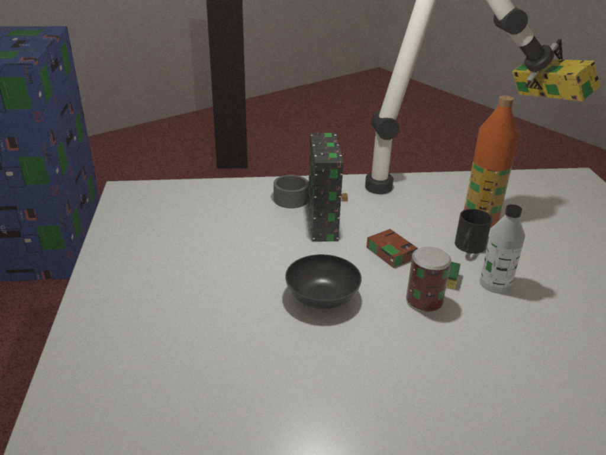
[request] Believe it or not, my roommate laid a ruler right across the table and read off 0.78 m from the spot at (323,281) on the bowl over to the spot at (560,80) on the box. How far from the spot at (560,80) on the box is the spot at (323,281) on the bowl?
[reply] 0.78 m
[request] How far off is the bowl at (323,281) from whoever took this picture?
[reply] ~1.219 m
